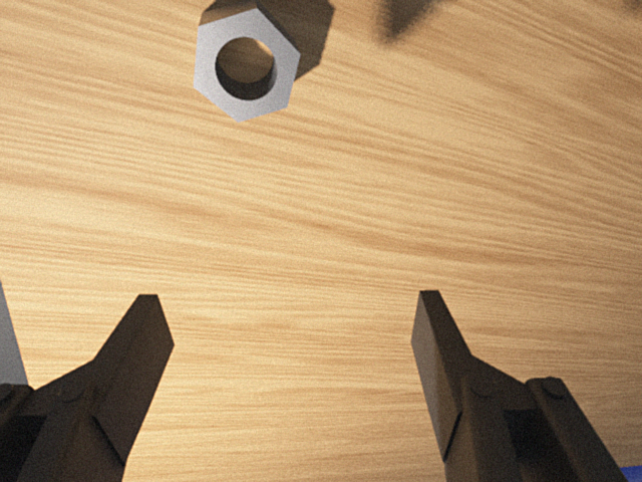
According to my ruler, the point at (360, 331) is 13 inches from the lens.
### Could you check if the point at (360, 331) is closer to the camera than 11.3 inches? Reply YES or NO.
NO

